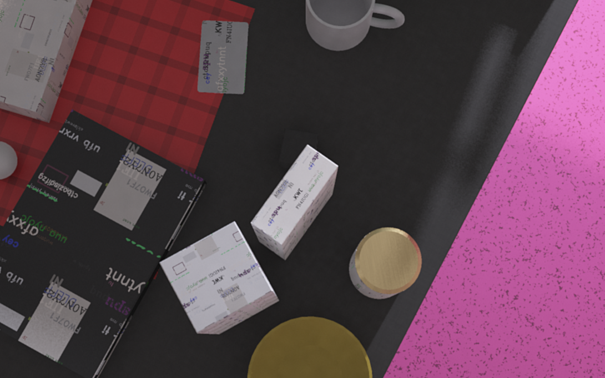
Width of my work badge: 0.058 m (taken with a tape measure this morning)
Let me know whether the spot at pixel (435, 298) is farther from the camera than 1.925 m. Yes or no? No
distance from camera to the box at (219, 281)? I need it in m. Somewhere near 0.799 m.
